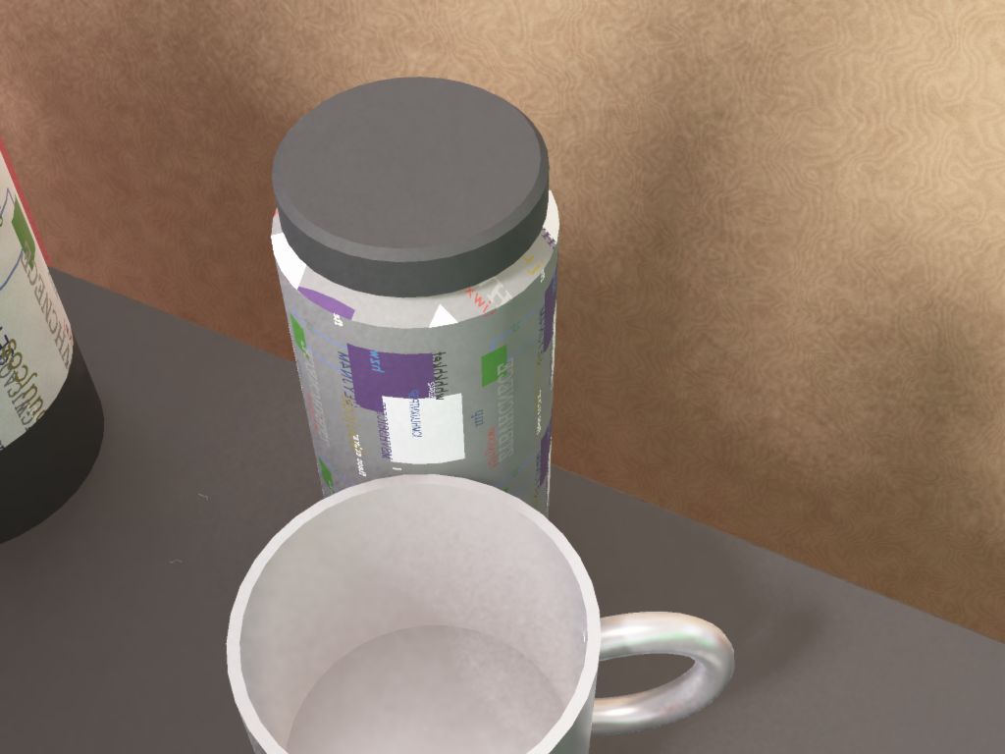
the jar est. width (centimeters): 6.5
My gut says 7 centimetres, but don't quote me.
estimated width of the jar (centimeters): 6.5
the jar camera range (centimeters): 27.4
